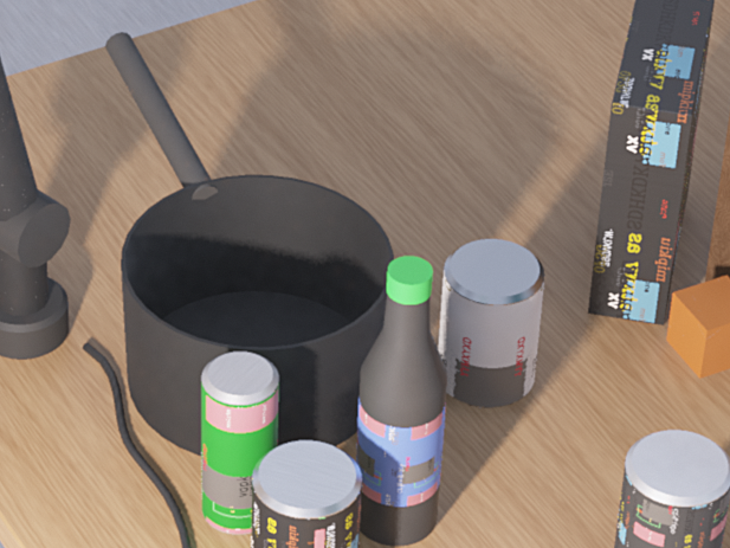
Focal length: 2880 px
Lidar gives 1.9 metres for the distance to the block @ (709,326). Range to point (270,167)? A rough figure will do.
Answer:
About 2.1 metres
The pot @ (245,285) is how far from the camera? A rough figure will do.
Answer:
About 2 metres
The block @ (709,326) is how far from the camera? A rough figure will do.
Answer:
1.9 metres
